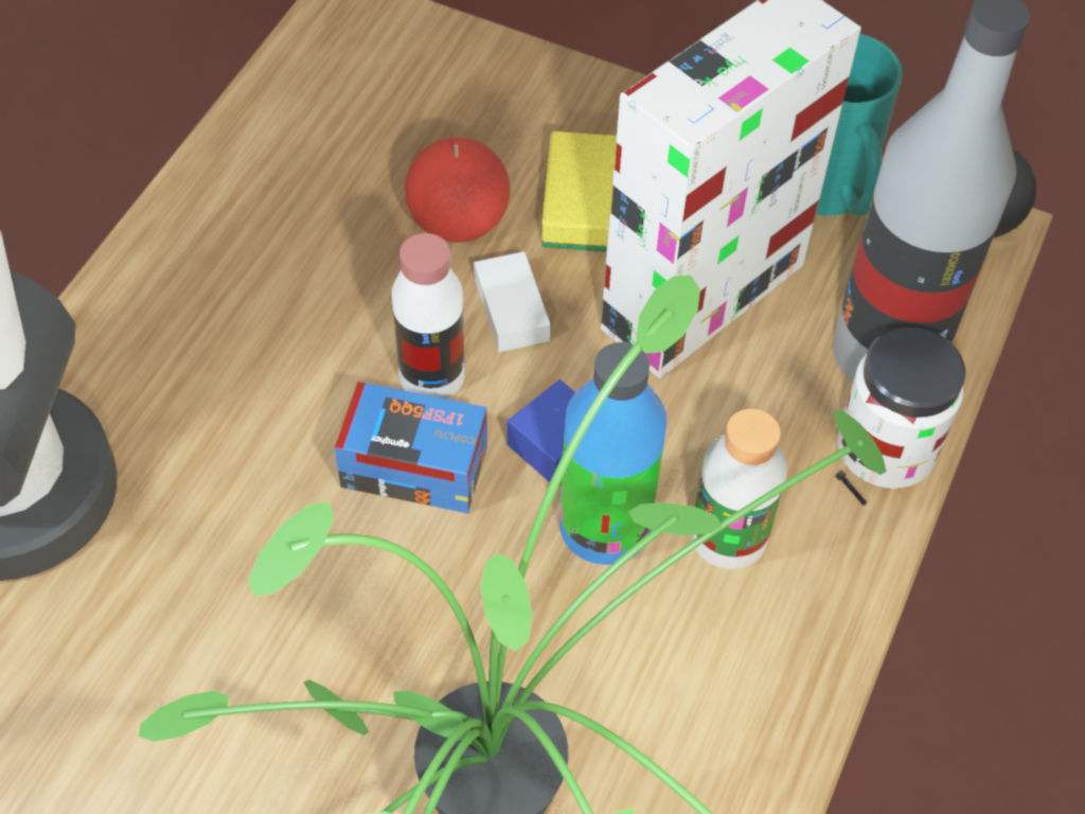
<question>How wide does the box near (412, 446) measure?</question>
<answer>90 mm</answer>
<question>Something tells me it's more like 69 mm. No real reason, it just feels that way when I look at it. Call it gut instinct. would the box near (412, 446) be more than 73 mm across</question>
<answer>yep</answer>
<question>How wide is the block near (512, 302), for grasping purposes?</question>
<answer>38 mm</answer>
